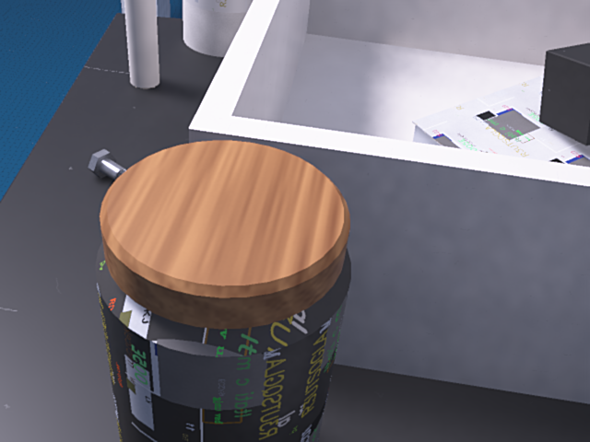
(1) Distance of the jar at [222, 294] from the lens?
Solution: 0.149 m
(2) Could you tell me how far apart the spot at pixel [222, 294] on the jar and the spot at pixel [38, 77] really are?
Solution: 2.426 m
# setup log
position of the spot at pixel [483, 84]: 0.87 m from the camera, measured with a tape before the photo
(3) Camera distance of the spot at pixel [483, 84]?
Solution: 0.87 m
